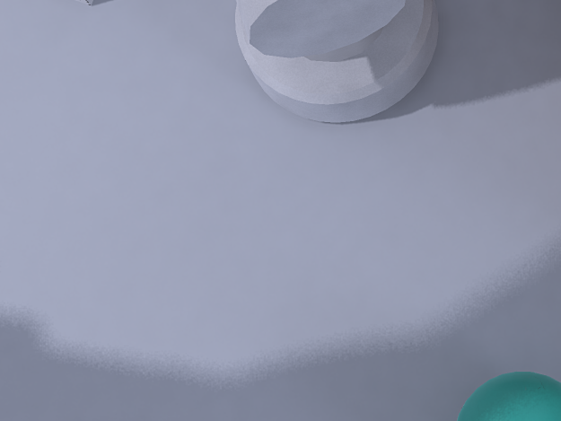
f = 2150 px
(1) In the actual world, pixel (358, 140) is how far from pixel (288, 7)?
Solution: 14.3 cm
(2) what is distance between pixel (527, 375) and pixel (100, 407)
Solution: 23.2 cm
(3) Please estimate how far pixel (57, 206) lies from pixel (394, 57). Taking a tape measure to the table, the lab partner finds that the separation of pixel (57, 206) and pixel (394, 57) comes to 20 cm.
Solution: 20 cm
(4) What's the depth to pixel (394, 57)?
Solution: 110.8 cm
